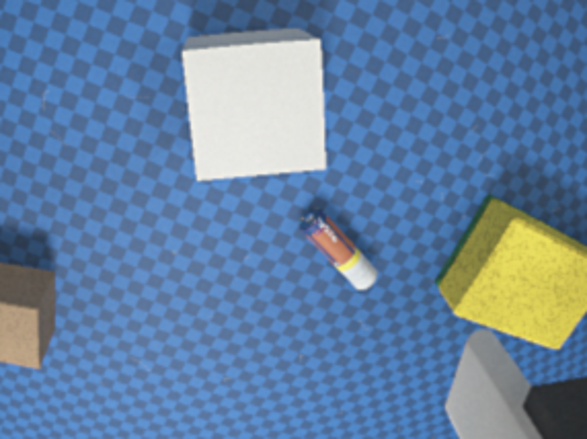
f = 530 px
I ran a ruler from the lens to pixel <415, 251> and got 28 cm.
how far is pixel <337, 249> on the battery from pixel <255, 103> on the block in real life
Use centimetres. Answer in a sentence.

From pixel <255, 103> on the block to pixel <337, 249> on the battery it is 9.6 cm.

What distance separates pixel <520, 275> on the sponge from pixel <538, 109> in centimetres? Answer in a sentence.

As the crow flies, pixel <520, 275> on the sponge to pixel <538, 109> is 8.5 cm.

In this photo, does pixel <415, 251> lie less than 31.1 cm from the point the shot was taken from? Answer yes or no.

Yes

